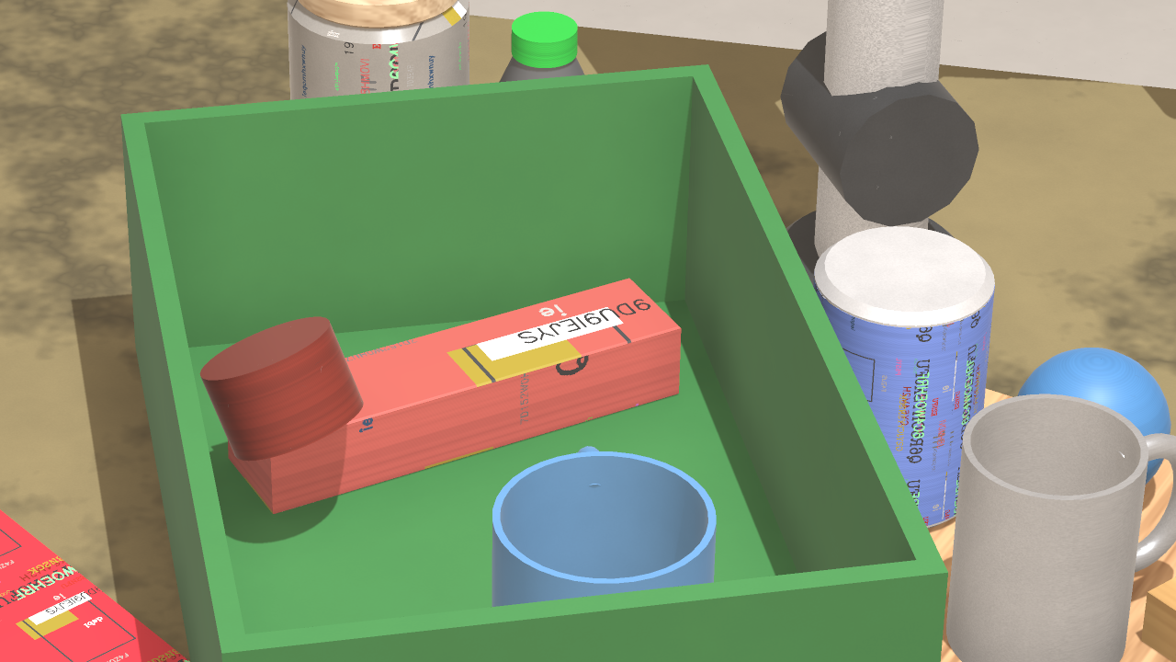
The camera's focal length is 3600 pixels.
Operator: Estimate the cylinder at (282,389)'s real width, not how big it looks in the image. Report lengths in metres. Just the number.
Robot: 0.06
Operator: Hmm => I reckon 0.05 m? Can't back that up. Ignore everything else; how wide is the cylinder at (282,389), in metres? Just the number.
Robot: 0.06
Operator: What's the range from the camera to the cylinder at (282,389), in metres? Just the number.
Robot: 1.44
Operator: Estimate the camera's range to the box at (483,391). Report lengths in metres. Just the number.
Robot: 1.53
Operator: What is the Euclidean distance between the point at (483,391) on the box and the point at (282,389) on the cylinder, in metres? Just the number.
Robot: 0.12
